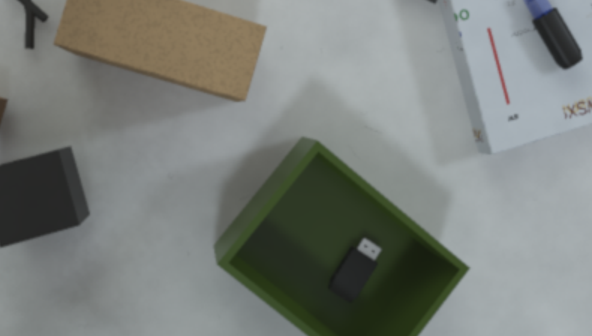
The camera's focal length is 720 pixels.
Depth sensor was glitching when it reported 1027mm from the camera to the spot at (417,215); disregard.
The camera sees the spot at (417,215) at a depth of 496mm.
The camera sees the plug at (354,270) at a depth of 480mm.
